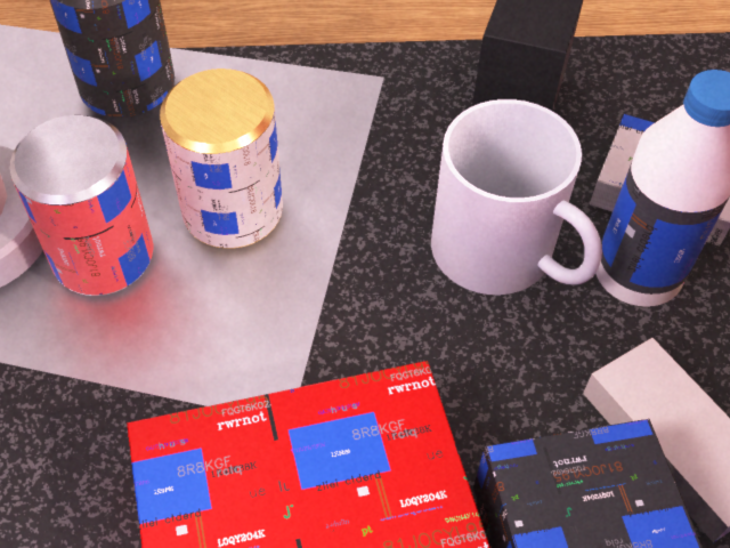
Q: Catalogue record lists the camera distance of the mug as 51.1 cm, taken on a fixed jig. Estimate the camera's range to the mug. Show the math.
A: Depth = 51.1 cm, as given
Answer: 51.1 cm
